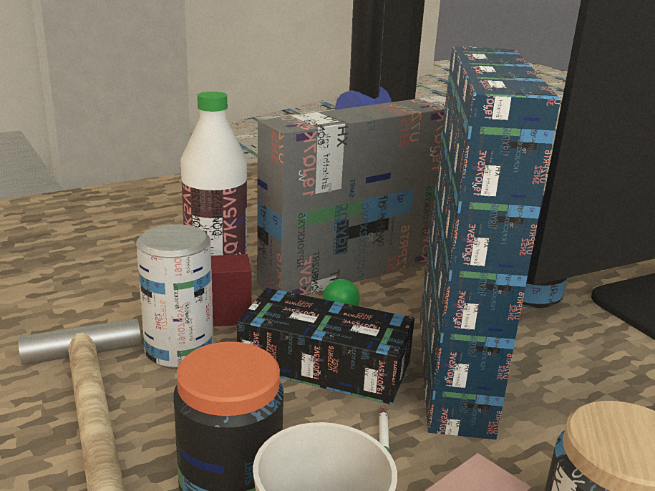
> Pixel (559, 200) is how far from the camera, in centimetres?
62 cm
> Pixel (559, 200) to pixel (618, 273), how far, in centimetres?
32 cm
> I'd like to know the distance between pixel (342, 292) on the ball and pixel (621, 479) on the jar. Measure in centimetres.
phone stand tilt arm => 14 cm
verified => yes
38 cm
